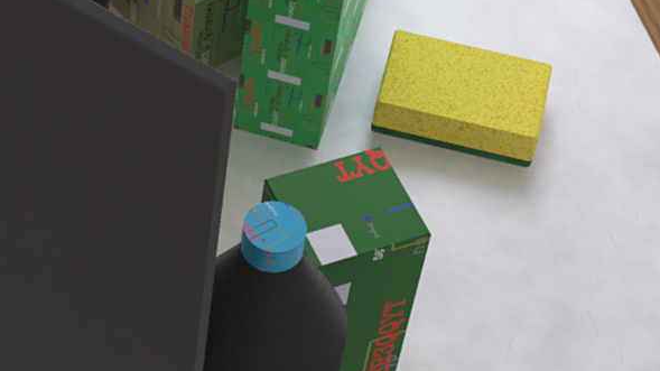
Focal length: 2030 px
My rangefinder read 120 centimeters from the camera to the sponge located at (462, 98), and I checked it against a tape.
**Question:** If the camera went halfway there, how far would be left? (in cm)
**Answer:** 60 centimeters.

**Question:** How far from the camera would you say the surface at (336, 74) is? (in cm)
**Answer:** About 118.8 centimeters.

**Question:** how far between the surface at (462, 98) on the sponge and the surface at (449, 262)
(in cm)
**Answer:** About 10.4 centimeters.

